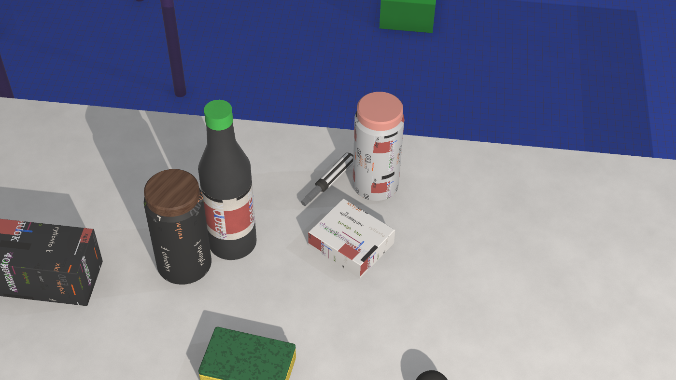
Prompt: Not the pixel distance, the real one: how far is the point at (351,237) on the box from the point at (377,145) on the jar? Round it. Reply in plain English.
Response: About 0.12 m apart.

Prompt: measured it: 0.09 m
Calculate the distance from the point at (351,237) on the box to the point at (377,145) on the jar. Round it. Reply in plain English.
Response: It's 0.09 m.

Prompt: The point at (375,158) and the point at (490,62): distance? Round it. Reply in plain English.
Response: I get 1.02 m.

